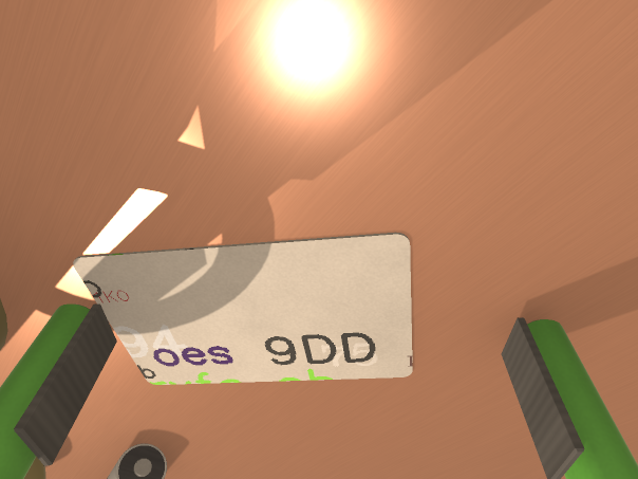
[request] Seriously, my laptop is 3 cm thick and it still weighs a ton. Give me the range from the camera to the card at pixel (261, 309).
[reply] ~11.3 cm
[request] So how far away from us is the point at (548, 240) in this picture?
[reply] ~9.4 cm
